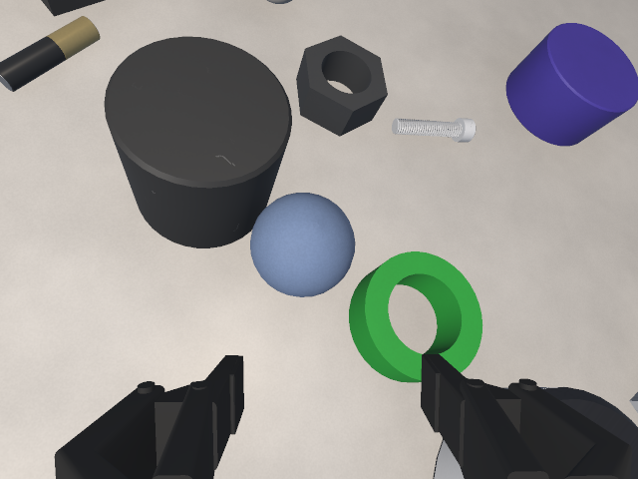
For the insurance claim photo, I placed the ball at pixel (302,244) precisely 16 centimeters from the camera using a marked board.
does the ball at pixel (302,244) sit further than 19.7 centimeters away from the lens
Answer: No
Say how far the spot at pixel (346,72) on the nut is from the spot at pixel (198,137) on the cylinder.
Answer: Approximately 13.8 centimeters
